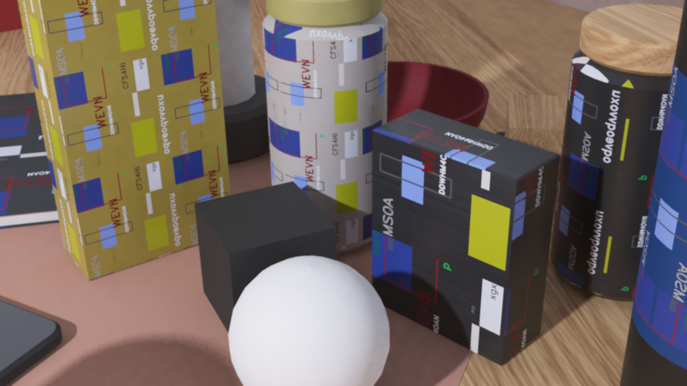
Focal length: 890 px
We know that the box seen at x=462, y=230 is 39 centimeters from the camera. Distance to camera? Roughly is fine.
39 centimeters

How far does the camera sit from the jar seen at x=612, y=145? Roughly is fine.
approx. 41 centimeters

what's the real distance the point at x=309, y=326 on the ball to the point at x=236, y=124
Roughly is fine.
approx. 26 centimeters

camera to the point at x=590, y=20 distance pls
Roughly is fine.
approx. 41 centimeters

